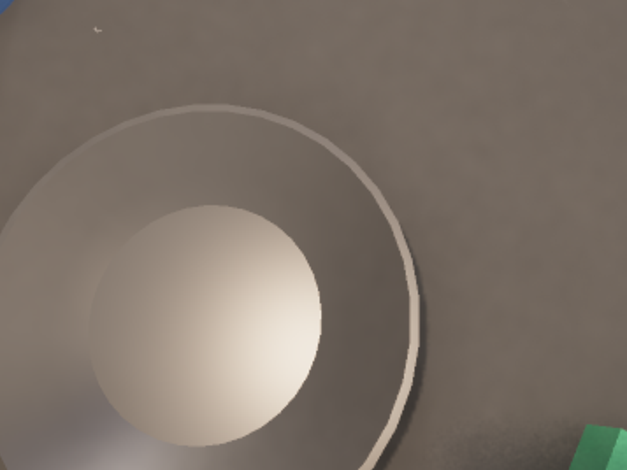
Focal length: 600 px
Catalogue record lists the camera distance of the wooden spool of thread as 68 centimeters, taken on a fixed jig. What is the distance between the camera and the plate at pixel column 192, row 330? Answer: 23.5 centimeters.
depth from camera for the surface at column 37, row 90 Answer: 27.6 centimeters.
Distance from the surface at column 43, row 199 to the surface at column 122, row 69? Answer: 7.5 centimeters.
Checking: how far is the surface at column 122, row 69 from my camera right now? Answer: 27.4 centimeters.
